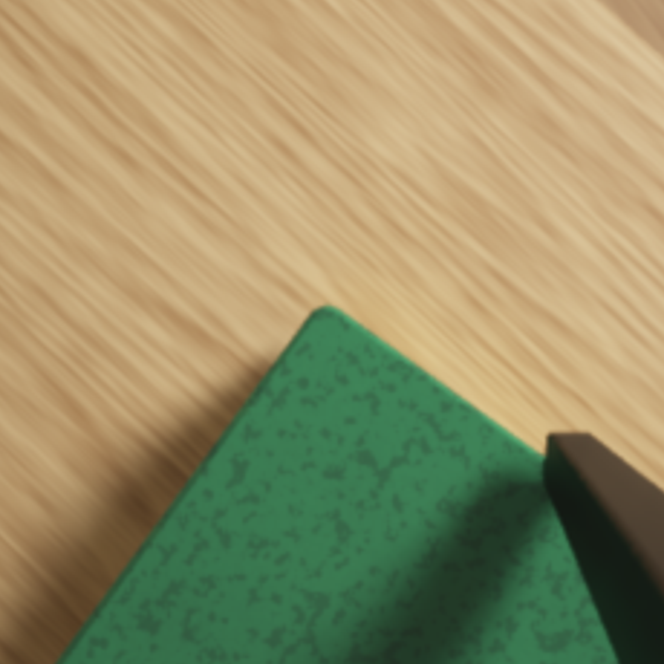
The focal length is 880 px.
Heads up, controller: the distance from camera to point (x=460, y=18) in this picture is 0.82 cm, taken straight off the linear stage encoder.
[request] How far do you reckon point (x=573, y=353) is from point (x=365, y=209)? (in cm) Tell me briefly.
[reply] Close to 4 cm.
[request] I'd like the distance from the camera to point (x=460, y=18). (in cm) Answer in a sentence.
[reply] It looks closer to 16 cm, so I'd double-check that 0.82 cm.
